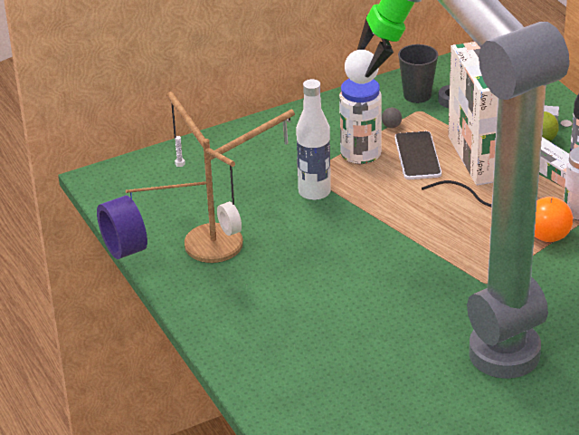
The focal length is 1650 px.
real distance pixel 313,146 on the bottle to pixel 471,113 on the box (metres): 0.3
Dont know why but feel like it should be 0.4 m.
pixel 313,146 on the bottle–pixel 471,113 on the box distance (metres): 0.3
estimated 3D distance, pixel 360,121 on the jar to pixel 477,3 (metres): 0.6
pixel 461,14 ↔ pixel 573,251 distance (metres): 0.6
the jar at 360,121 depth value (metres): 3
